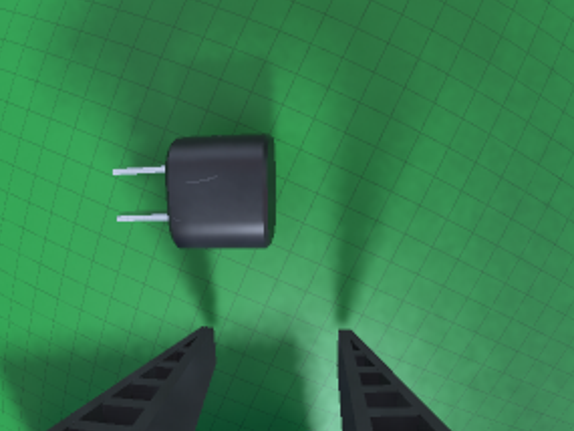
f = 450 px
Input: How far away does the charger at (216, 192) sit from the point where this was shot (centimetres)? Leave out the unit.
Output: 10.5
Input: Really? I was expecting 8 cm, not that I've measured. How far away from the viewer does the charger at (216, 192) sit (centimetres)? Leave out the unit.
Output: 10.5
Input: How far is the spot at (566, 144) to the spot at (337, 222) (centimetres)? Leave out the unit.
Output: 7.8
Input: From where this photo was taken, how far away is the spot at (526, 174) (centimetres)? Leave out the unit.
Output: 12.6
